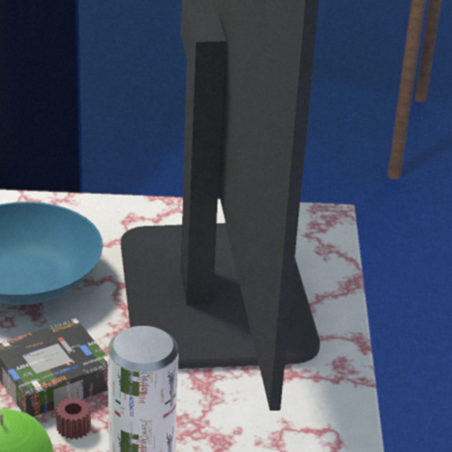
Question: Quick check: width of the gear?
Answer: Approximately 2.8 cm.

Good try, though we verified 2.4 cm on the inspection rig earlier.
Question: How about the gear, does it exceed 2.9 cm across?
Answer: No.

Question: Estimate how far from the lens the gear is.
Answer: Approximately 92.9 cm.

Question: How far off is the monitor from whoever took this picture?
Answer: Approximately 82.6 cm.

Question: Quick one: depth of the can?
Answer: Approximately 84.5 cm.

